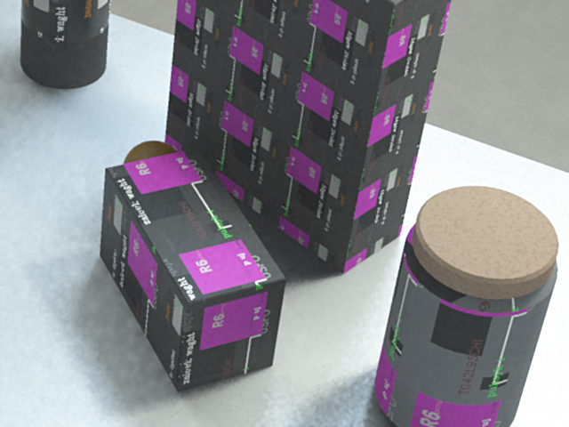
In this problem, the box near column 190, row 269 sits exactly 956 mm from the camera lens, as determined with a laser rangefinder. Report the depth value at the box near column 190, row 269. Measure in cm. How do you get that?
Distance from the camera ≈ 95.6 cm (from the question)
So the depth is 95.6 cm.
